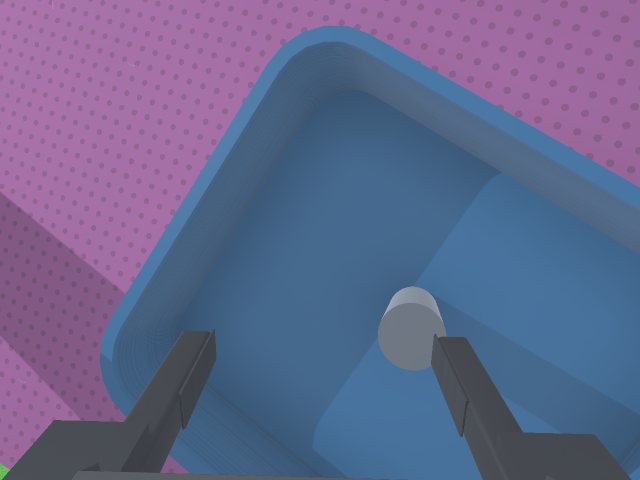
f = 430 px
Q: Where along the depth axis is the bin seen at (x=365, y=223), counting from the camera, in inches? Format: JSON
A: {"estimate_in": 9.2}
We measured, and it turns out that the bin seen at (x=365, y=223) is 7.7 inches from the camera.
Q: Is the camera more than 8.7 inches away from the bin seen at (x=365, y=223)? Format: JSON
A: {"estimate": false}
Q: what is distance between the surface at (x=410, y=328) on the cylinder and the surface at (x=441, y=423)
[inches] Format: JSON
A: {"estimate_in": 3}
